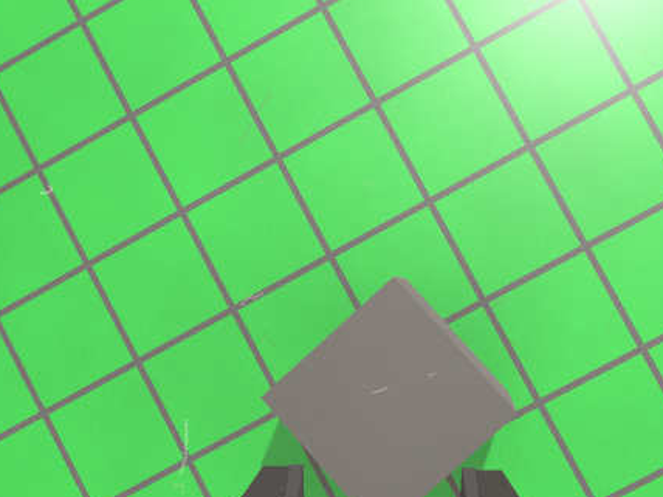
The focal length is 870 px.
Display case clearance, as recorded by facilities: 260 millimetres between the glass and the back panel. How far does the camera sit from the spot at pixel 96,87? 210 millimetres.
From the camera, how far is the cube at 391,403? 162 millimetres.
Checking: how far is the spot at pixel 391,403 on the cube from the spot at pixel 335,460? 15 millimetres.
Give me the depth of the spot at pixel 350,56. 201 millimetres.
